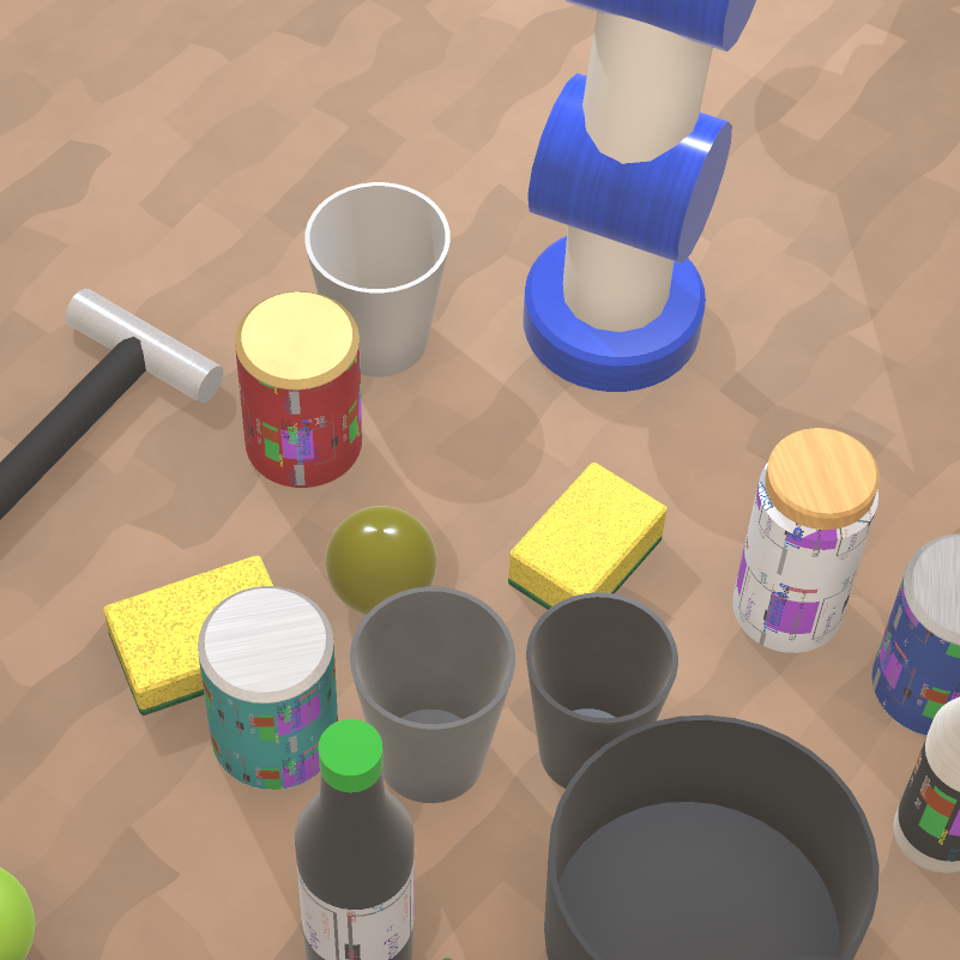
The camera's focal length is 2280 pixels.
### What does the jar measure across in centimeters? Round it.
6 cm

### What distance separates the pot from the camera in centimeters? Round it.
126 cm

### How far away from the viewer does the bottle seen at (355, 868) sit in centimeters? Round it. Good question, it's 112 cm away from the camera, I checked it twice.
112 cm

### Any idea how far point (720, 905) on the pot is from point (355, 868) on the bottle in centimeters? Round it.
25 cm

